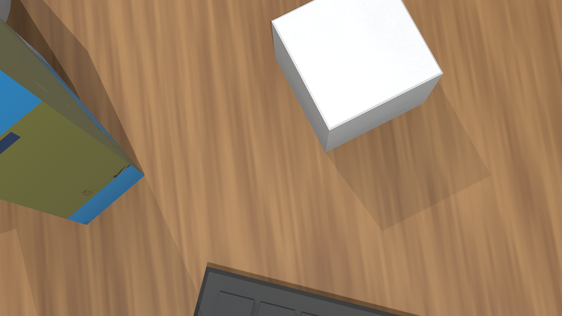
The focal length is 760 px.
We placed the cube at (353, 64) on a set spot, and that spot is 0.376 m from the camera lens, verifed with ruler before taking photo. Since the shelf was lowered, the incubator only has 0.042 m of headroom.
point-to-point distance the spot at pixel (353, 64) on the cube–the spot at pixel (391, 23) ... 0.029 m.
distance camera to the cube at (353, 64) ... 0.376 m.
